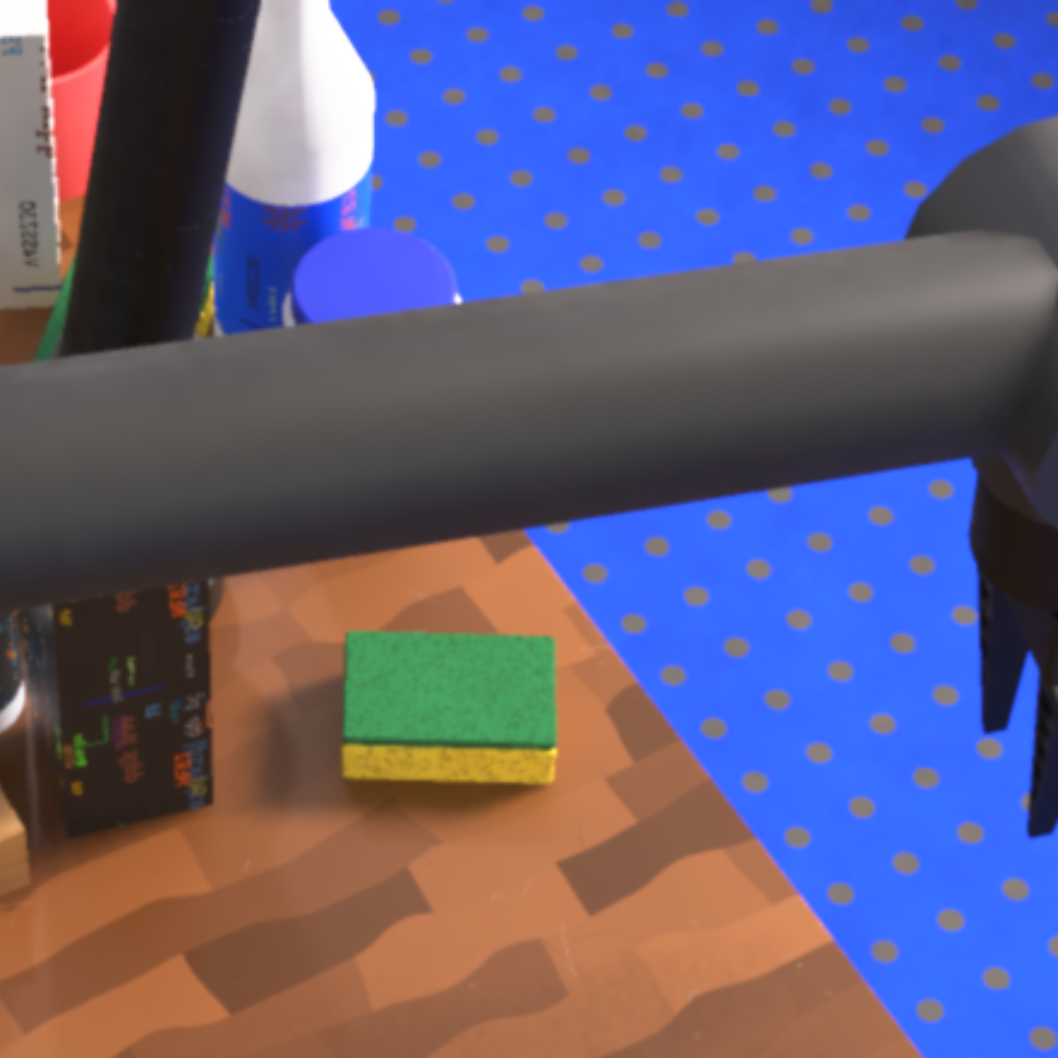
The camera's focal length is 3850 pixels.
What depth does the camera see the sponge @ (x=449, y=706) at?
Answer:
1.77 meters
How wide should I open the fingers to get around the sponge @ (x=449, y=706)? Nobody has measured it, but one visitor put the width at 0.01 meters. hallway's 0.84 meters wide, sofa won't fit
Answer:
0.07 meters
